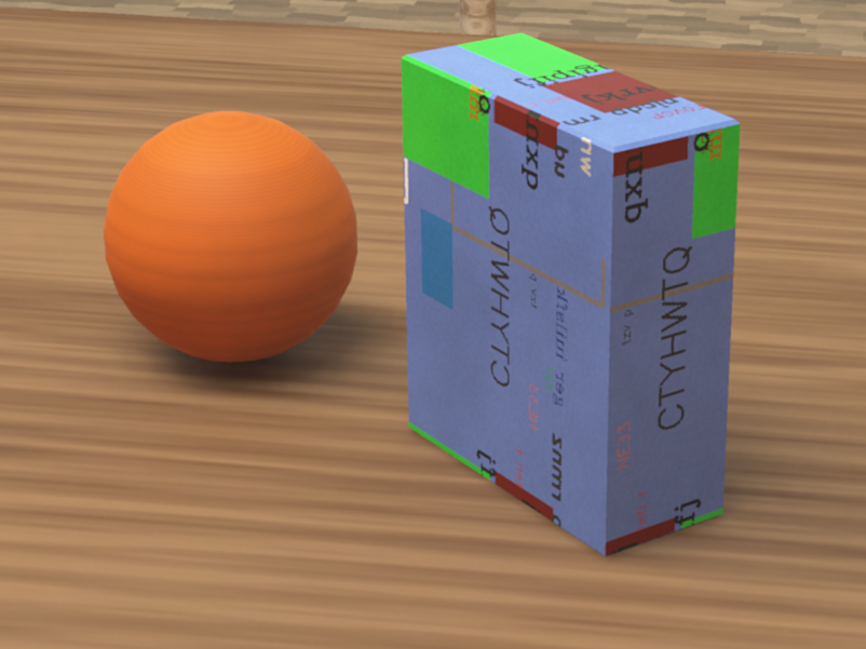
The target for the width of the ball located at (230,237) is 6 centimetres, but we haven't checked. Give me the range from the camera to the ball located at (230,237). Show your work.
Actual size ≈ 5.5 cm
Opposite edges: (104, 236), (356, 236)
Size in the image = 356 − 104 = 252 px
Focal length ≈ 2240 px
Depth = focal length × actual size / size in the image = 2240 × 5.5 / 252 = 48.9 cm
